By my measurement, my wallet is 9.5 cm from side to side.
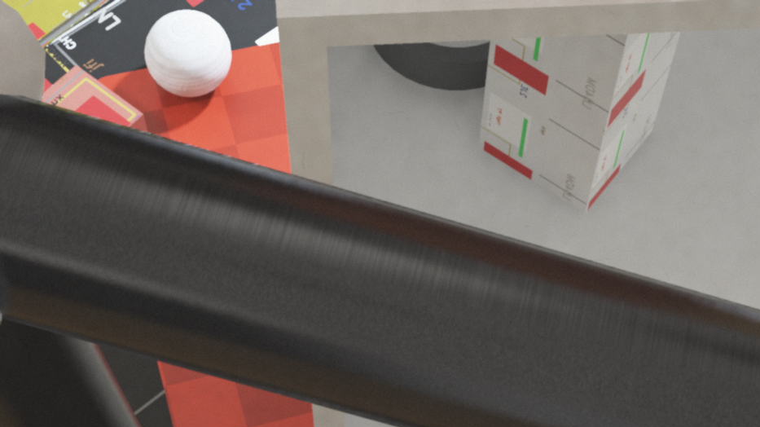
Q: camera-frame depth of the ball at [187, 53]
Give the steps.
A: True size ≈ 6.3 cm
Edge pixels: (153, 26), (222, 80)
Size in the image = √((222 − 153)² + (80 − 26)²) = 88 px
Focal length ≈ 1470 px
Depth = focal length × true size ÷ size in the image = 1470 × 6.3 ÷ 88 = 105.2 cm
